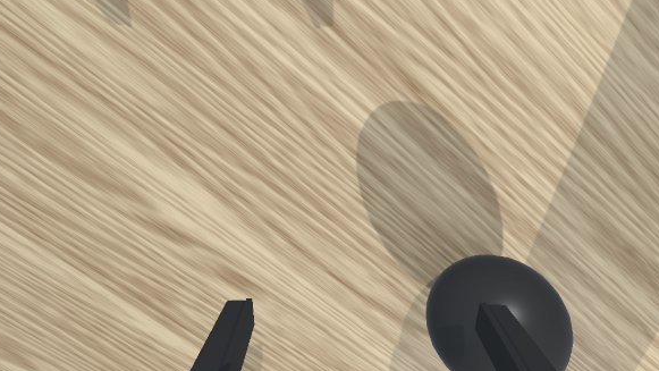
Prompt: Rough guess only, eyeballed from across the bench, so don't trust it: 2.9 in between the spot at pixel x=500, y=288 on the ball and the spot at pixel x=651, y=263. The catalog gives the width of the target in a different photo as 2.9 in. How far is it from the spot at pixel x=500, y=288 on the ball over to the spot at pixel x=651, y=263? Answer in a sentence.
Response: I get 4.8 in.

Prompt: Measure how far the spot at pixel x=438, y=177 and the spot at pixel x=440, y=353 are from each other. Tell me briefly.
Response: Around 3.5 in.

